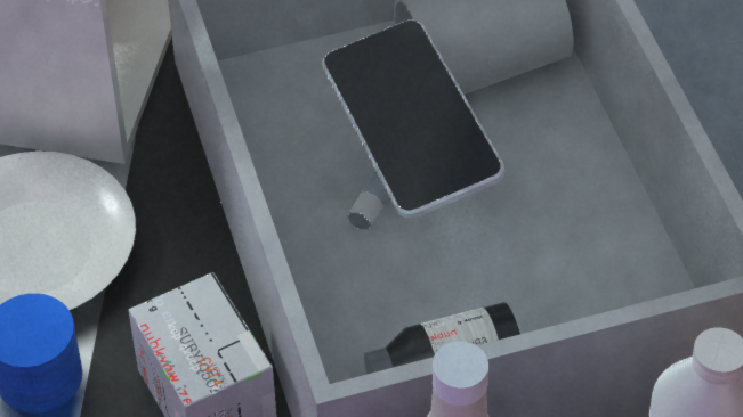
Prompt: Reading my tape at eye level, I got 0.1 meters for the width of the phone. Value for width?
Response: 0.1 meters

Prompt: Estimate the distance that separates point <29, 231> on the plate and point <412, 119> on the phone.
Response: 0.37 meters

